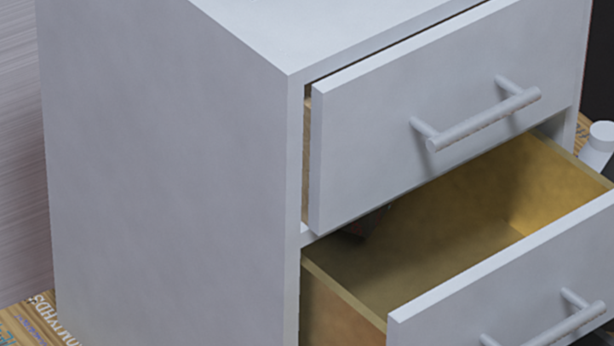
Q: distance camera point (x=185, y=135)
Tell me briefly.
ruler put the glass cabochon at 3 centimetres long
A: I'd say 161 centimetres.
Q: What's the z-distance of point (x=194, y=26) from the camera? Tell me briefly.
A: I'd estimate 153 centimetres.
